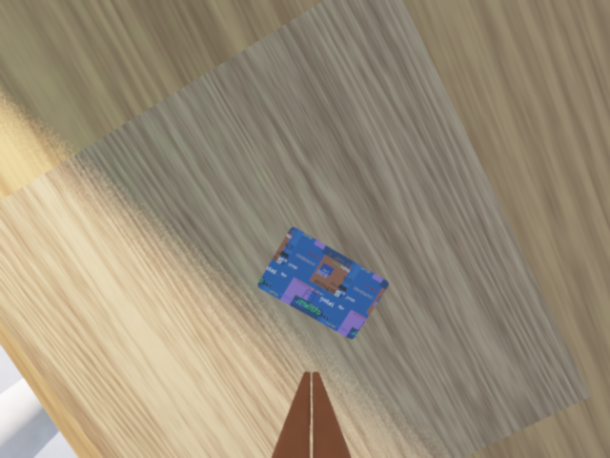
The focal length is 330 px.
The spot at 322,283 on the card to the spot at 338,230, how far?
Roughly 4.2 cm
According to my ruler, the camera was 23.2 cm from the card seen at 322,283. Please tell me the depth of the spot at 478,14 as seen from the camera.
Roughly 20.6 cm
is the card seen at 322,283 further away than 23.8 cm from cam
No
